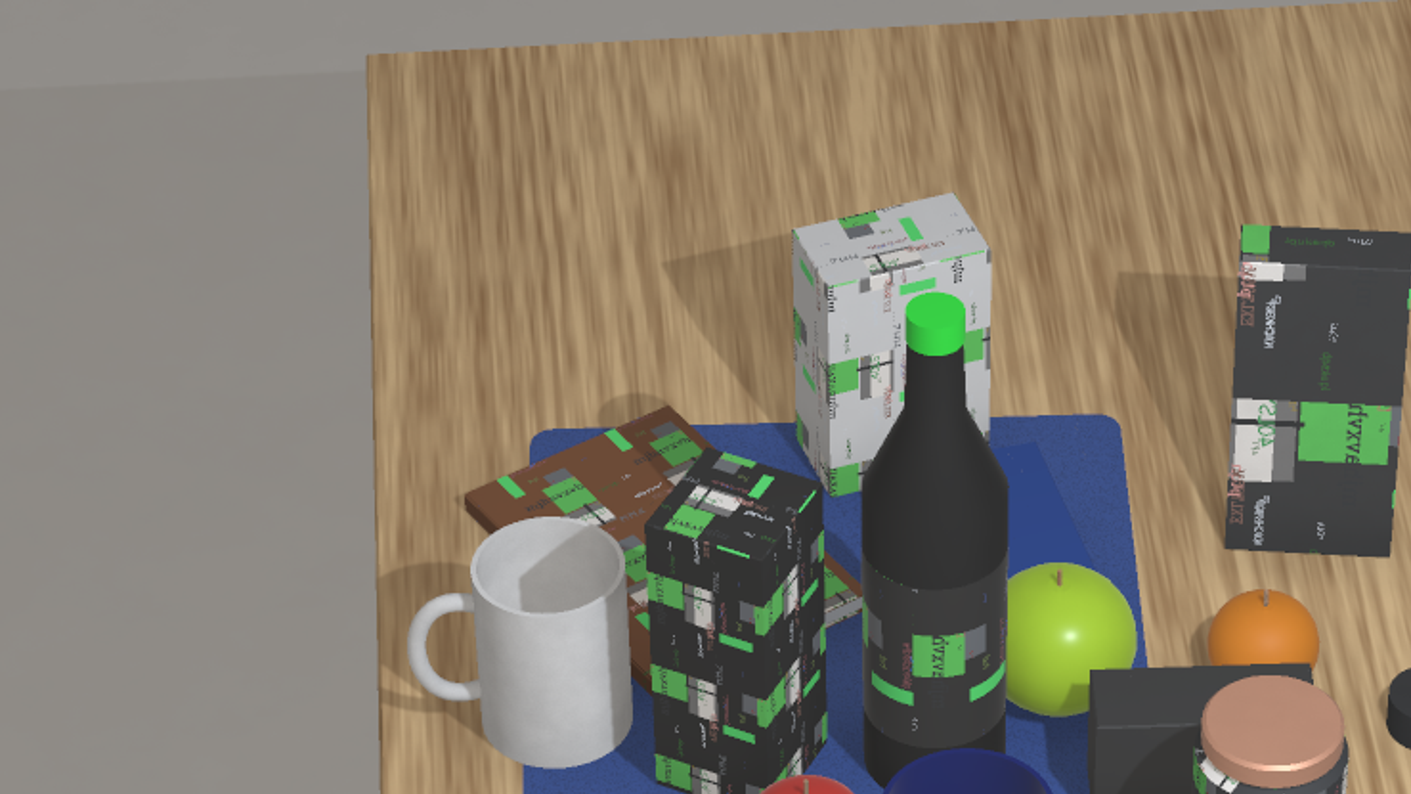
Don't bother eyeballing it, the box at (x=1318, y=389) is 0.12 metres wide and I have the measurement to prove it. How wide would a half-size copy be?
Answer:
Going by the figure you gave, it's 0.06 metres.
